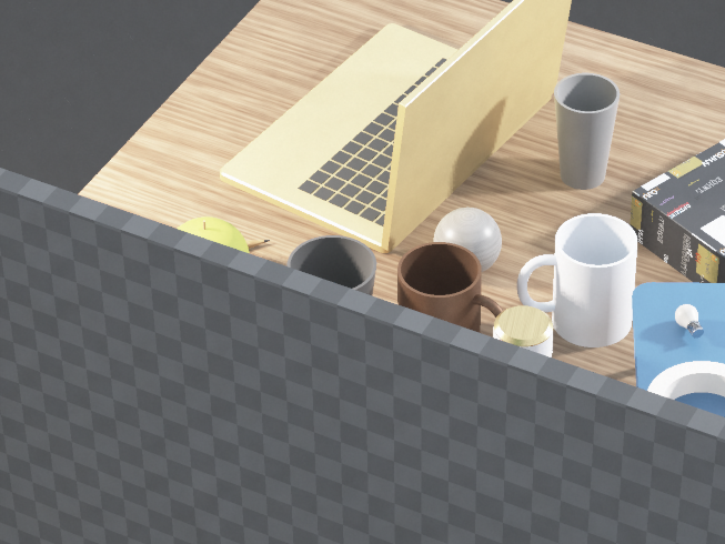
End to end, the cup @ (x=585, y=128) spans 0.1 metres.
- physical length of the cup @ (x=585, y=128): 0.1 metres.
